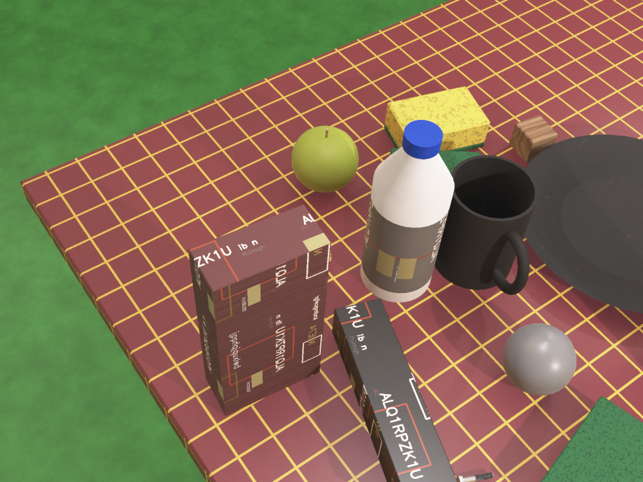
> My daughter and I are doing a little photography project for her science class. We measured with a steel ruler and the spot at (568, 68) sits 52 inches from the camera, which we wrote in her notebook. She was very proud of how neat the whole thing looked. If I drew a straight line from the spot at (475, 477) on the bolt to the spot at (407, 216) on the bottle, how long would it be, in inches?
11.5 inches
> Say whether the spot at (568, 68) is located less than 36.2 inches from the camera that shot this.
no
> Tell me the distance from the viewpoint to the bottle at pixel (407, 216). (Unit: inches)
35 inches
